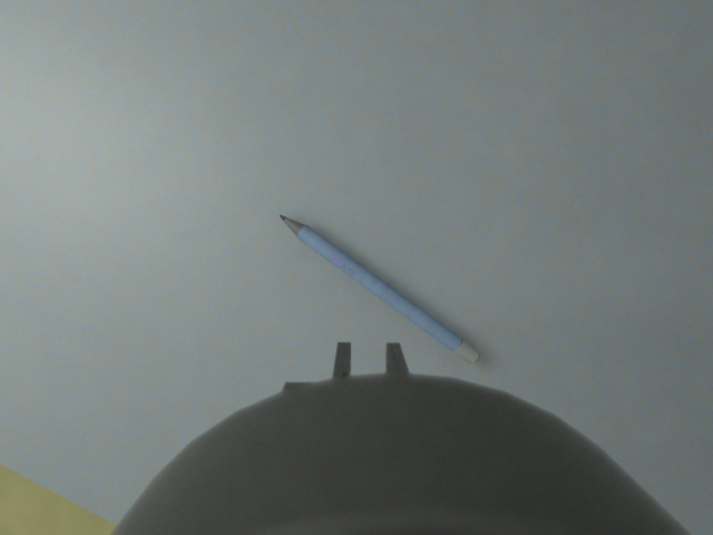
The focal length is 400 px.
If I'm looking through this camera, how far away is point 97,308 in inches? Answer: 9.4 inches.
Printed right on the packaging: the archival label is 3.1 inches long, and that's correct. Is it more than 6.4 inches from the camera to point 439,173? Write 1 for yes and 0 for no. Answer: 1
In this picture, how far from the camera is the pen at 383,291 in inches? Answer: 8.7 inches.
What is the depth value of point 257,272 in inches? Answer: 9.2 inches.
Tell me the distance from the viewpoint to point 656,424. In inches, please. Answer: 9 inches.
